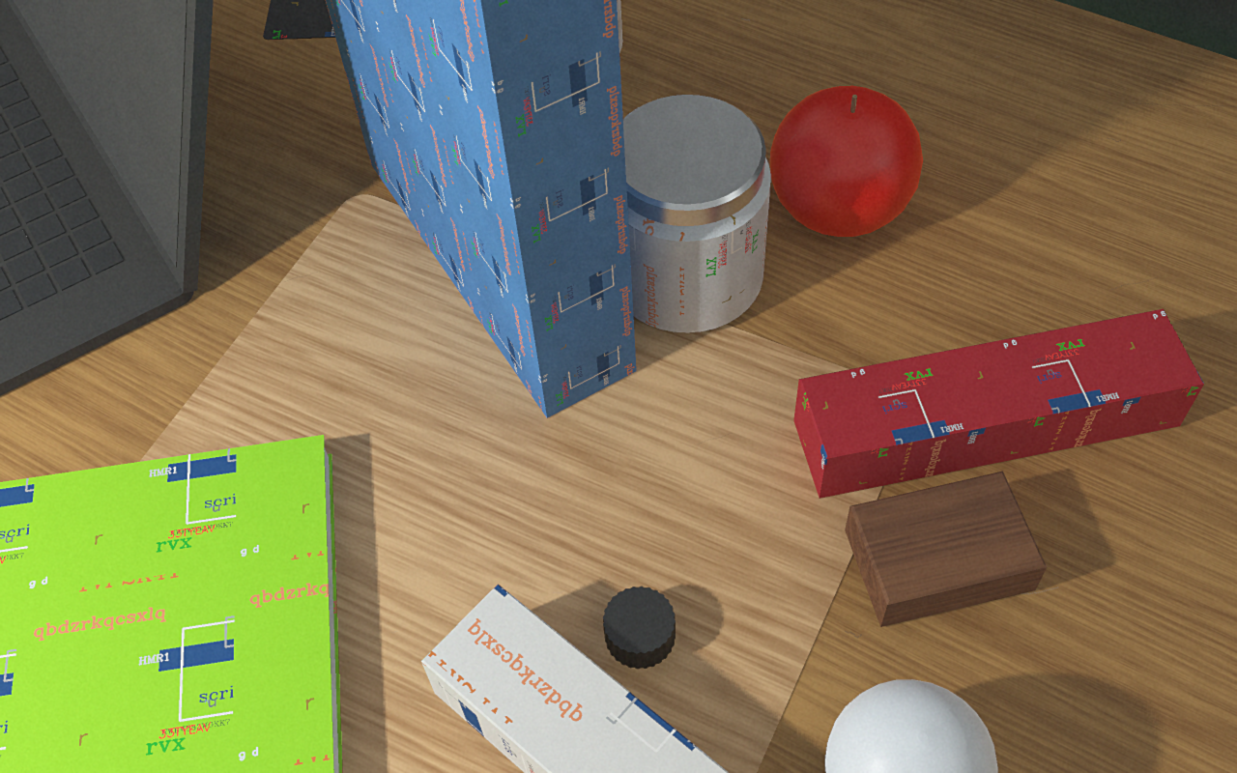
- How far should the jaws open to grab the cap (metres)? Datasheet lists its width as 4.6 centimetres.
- It's 0.046 m.
